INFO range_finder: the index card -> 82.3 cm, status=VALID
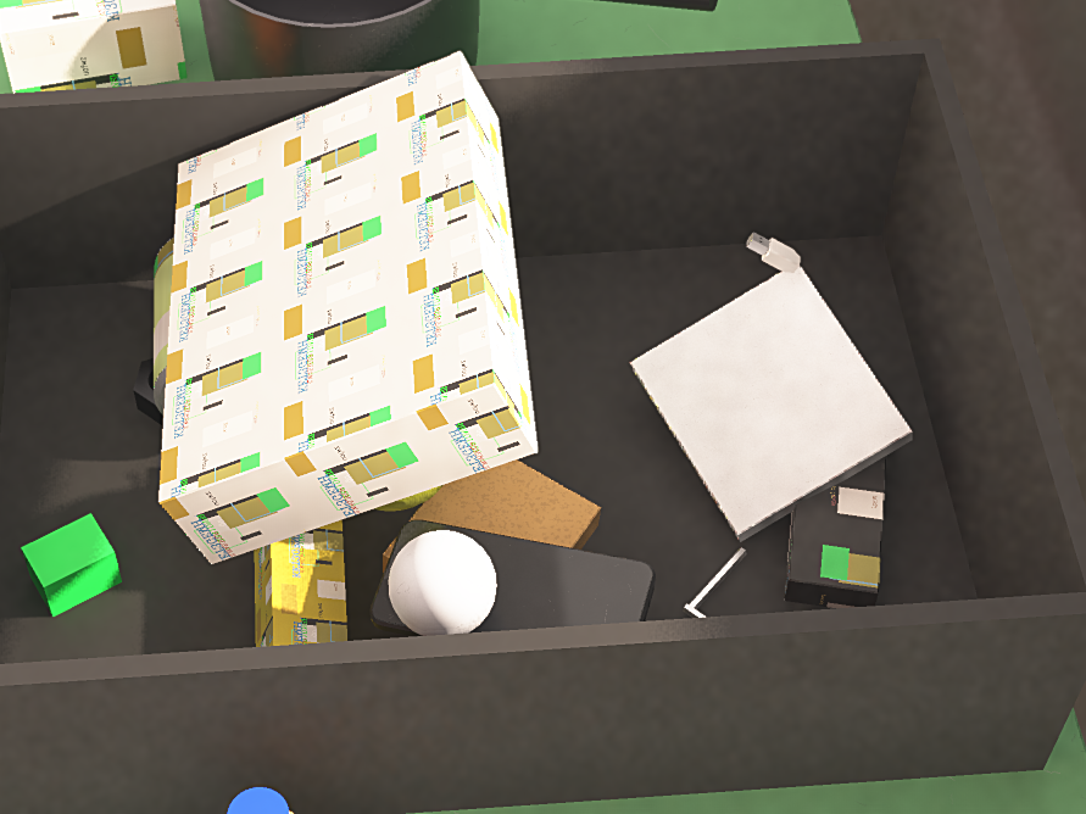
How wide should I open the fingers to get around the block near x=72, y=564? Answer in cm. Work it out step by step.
Distance ≈ 119.0 cm
Edges: (34, 583), (110, 545)
Span in the image = sqrt((110 - 34)^2 + (583 - 545)^2) = 85 px
Focal length ≈ 2070 px
Physical span = distance * span in the image / focal length = 119.0 * 85 / 2070 = 4.9 cm
